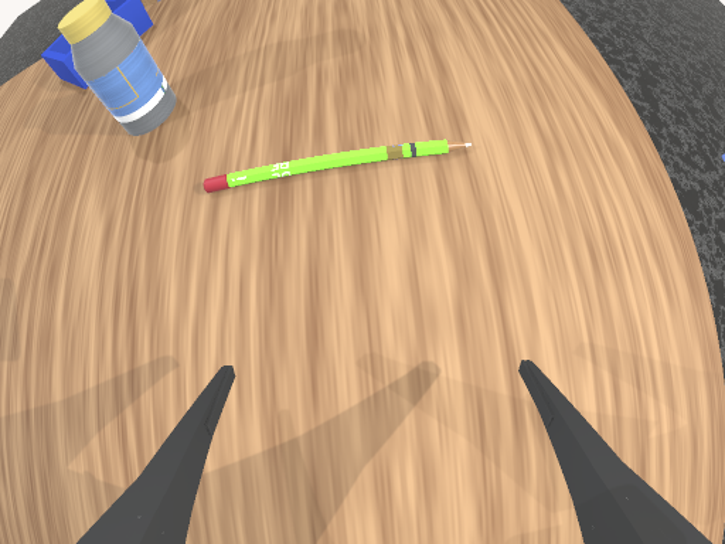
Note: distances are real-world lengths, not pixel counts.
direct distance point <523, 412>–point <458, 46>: 22.5 cm.
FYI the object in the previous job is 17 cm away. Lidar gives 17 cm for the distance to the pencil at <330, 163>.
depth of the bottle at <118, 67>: 14.6 cm.
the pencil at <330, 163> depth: 17 cm.
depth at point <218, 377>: 10.8 cm.
